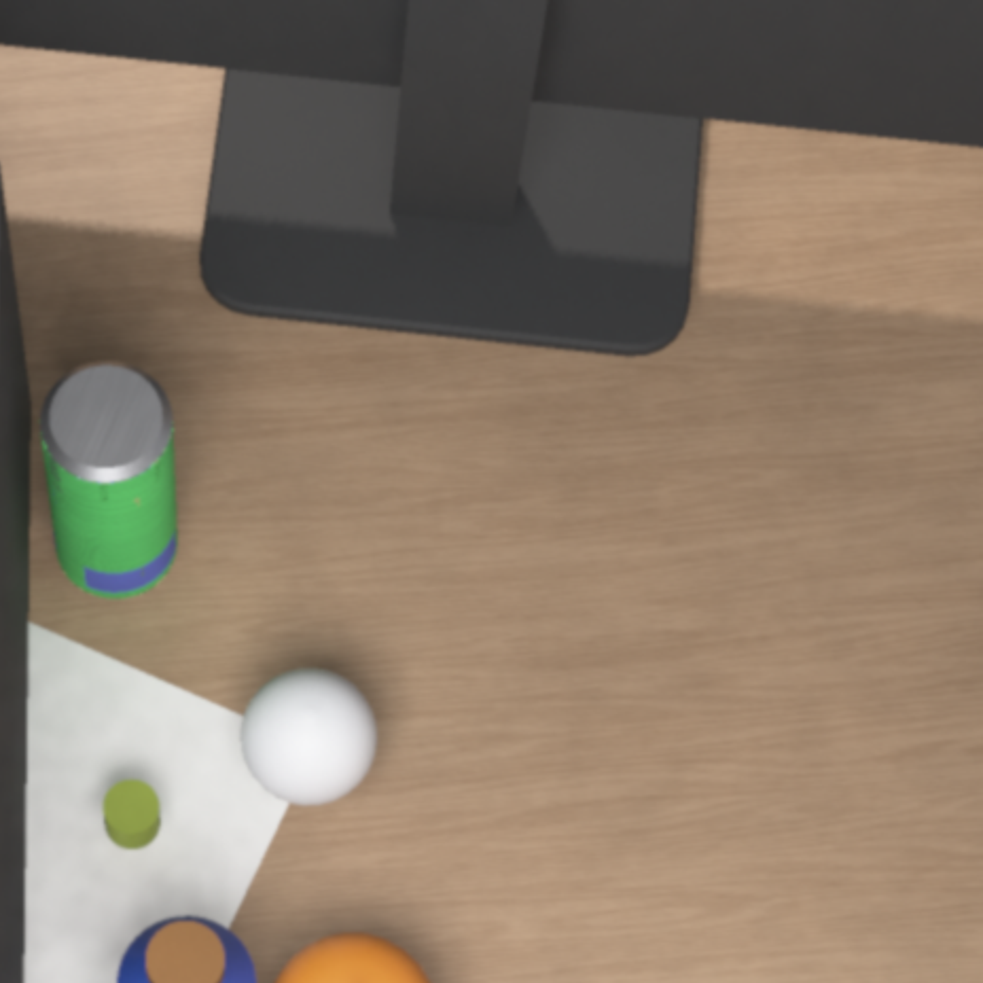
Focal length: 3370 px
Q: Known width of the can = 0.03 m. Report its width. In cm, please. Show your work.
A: True size ≈ 3.0 cm (given)
There's nothing to calculate: the width is 3.0 cm.
